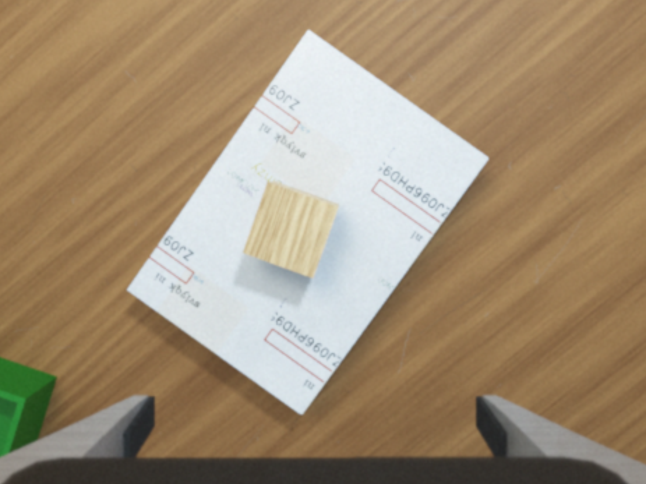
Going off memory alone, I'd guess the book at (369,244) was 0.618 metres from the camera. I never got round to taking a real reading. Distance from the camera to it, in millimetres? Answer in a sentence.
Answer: Relative to the camera, the book at (369,244) sits at a depth of 347 millimetres.
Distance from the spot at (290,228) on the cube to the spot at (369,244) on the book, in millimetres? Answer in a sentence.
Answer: Taking depth into account, the spot at (369,244) on the book and the spot at (290,228) on the cube are 57 millimetres apart.
